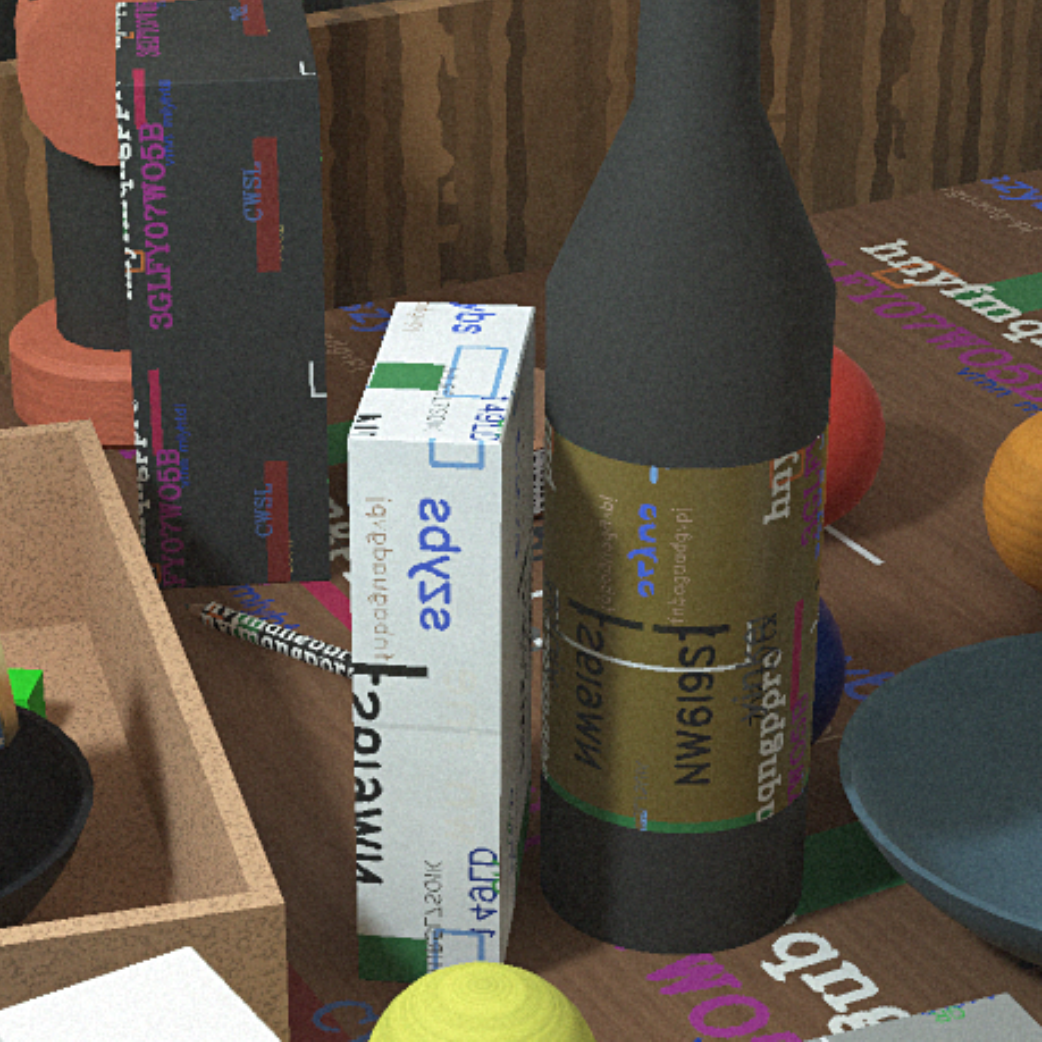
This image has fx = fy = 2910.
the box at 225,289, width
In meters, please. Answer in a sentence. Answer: The true width of the box at 225,289 is 0.065m.
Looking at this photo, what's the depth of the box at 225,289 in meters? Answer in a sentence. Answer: The scene depth at the box at 225,289 is 0.975m.
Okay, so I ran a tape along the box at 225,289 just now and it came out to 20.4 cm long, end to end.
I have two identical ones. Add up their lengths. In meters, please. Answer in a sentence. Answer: Going by the figure you gave, it's 0.408m.
